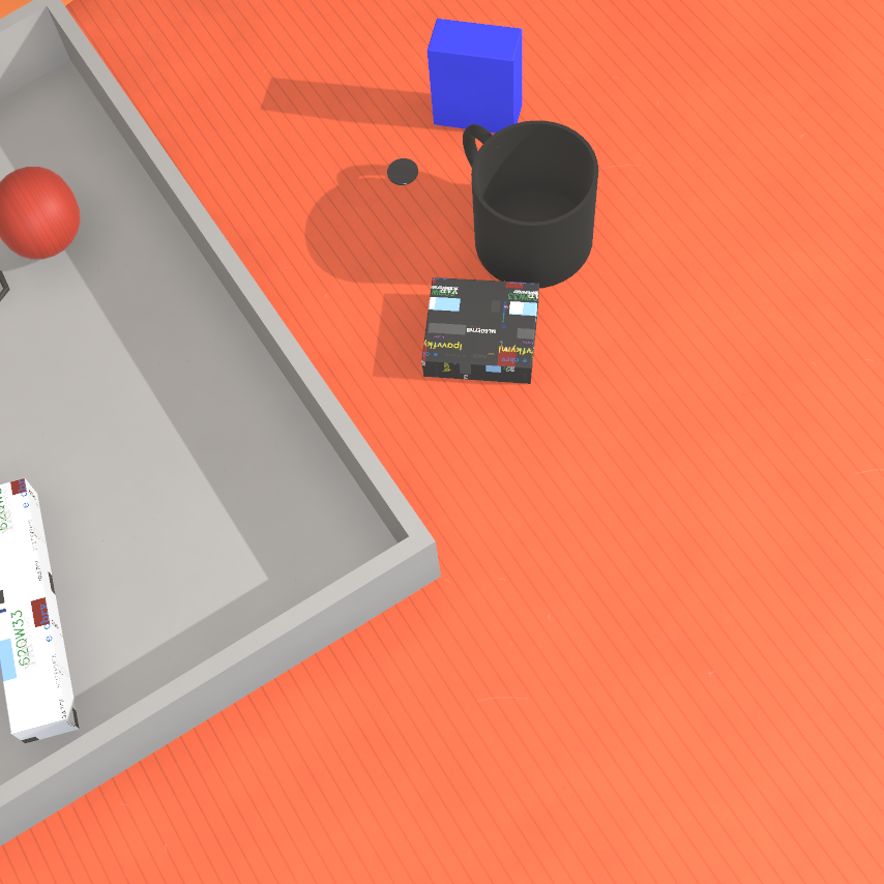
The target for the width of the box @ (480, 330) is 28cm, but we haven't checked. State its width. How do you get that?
Depth ≈ 109.2 cm
Edges: (427, 326), (534, 333)
Span in the image = √((534 − 427)² + (333 − 326)²) = 107 px
Focal length ≈ 1450 px
Actual span = depth × span in the image / focal length = 109.2 × 107 / 1450 = 8.1 cm
